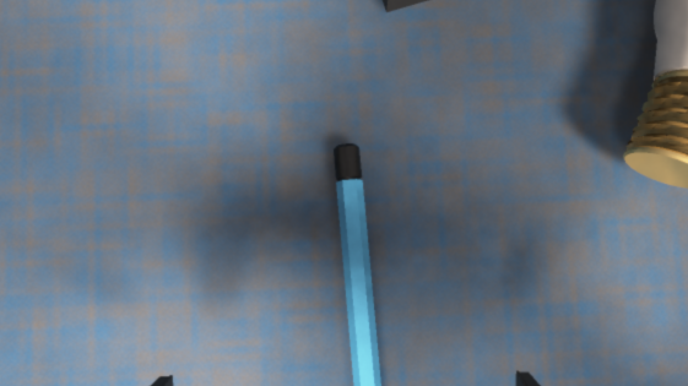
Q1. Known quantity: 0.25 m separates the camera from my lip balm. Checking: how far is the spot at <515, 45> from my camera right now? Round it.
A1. 0.18 m

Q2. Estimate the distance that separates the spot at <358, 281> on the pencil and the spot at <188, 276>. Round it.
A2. 0.05 m

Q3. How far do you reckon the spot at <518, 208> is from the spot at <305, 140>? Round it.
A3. 0.07 m

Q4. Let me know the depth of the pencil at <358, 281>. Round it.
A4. 0.17 m

